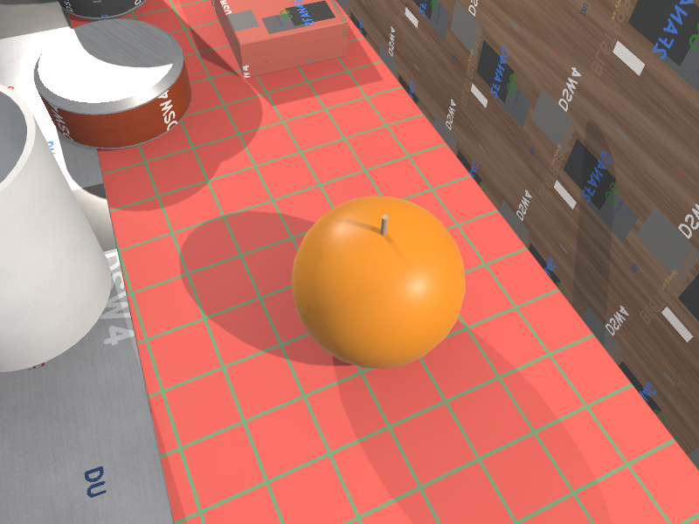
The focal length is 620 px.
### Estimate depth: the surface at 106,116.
341 mm from the camera.

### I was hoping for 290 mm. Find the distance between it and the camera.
About 341 mm from the camera.

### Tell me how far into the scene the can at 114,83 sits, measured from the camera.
That's 347 mm.

